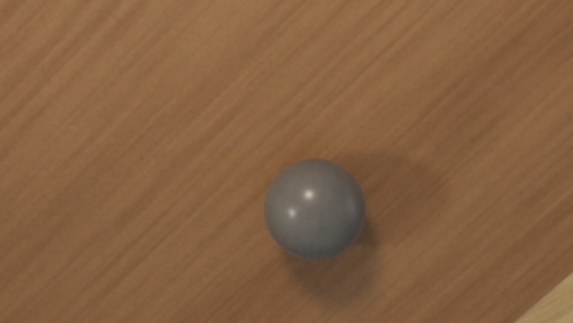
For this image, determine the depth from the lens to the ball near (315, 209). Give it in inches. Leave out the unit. 8.8
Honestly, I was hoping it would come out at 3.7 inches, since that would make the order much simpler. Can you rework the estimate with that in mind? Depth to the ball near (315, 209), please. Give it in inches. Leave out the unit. 8.8
